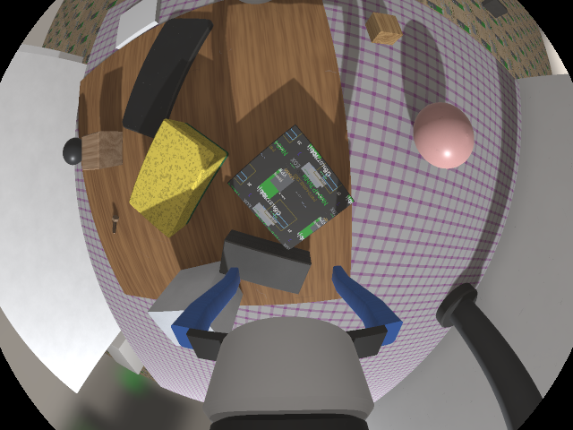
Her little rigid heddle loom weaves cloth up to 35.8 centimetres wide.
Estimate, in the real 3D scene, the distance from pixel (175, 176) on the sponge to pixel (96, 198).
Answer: 19.5 centimetres
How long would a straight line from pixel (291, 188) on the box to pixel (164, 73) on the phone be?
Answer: 18.1 centimetres
